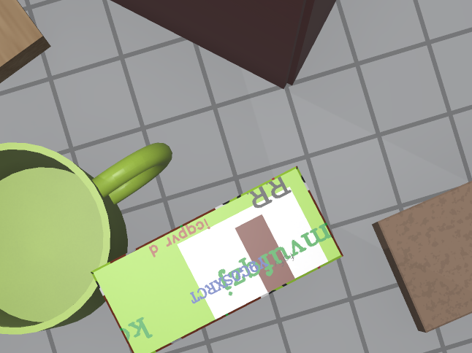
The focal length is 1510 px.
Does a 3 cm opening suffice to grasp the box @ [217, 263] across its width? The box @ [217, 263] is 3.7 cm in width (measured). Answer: no
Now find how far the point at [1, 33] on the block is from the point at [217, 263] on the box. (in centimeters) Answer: 22.1 cm
